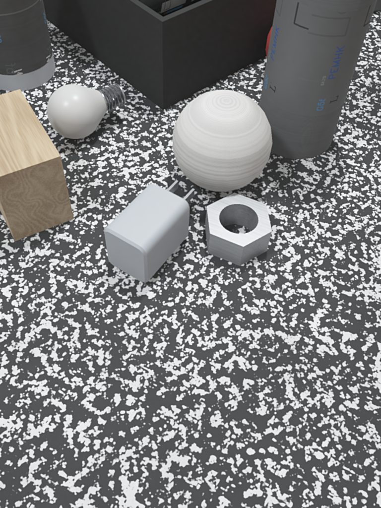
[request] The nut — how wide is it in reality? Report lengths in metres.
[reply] 0.042 m.
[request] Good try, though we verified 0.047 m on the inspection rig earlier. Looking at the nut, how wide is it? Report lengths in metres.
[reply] 0.047 m.
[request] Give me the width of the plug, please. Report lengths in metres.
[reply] 0.065 m.
